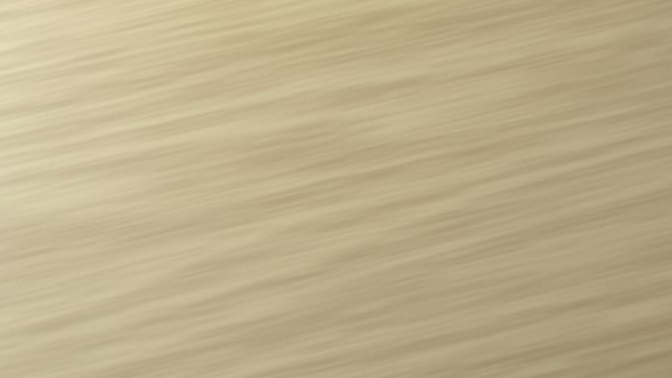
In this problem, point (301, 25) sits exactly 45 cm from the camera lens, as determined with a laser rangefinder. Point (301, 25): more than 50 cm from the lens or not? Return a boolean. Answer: false
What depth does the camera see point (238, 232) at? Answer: 42.8 cm
